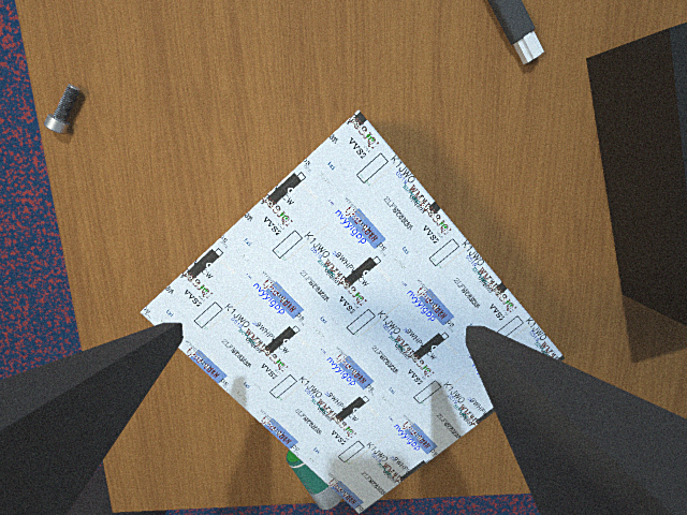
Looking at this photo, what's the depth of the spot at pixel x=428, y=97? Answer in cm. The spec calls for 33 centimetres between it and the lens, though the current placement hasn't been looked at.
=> 29 centimetres
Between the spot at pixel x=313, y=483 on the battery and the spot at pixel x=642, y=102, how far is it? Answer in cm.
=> 34 centimetres
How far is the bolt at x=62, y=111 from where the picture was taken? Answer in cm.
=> 27 centimetres
